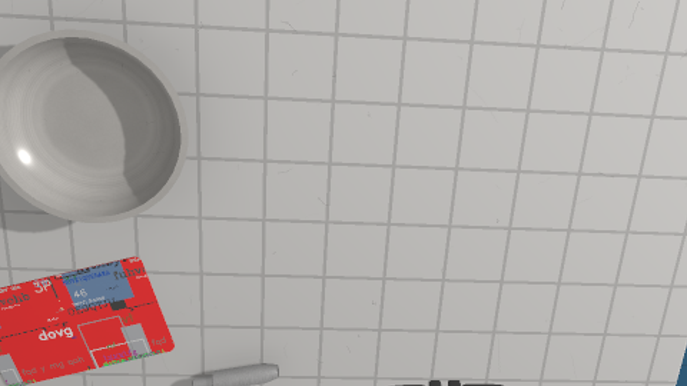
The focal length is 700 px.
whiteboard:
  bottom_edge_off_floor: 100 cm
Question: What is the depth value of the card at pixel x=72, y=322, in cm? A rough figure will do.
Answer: 35 cm

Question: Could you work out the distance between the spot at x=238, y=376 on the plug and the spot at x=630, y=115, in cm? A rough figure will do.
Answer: 23 cm

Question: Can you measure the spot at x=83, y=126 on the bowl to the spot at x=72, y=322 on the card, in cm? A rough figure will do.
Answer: 10 cm

